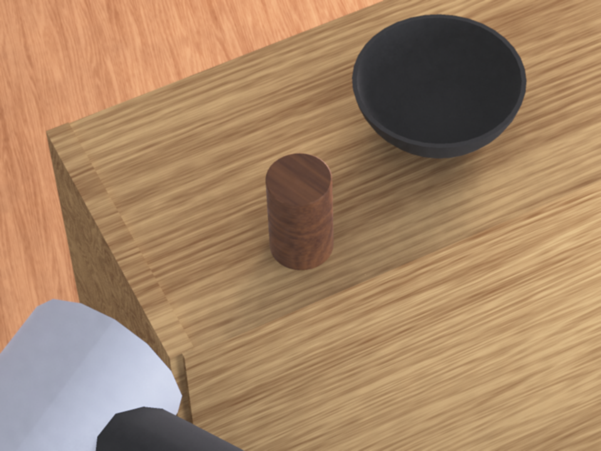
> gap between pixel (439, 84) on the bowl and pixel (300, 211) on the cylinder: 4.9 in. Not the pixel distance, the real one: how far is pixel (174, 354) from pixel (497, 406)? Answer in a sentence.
I get 8.9 in.
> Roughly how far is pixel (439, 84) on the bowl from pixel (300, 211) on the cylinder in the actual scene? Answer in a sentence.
That's given as 4.9 in.
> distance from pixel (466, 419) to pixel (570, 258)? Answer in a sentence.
I get 4.6 in.
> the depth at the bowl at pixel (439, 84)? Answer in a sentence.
That's 37.8 in.
